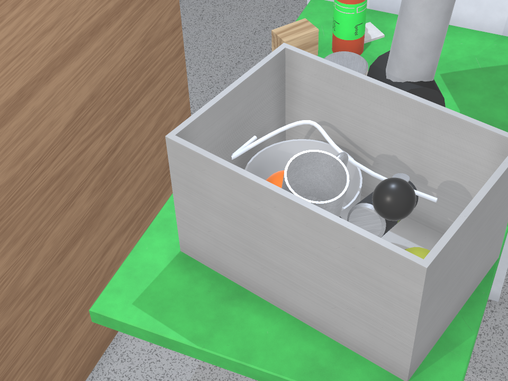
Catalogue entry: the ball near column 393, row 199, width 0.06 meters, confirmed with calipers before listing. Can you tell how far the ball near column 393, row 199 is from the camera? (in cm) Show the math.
True size ≈ 6.0 cm (as stated)
Edges: (372, 198), (415, 198)
Size in the image = 415 - 372 = 43 px
Focal length ≈ 840 px
Depth = focal length · true size / size in the image = 840 · 6.0 / 43 = 117.2 cm
